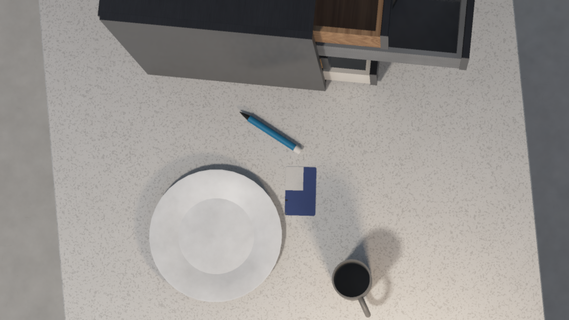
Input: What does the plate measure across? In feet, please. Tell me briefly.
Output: Probably around 0.8 feet.
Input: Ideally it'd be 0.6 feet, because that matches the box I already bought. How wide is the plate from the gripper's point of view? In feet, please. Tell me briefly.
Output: My estimate is 0.8 feet.
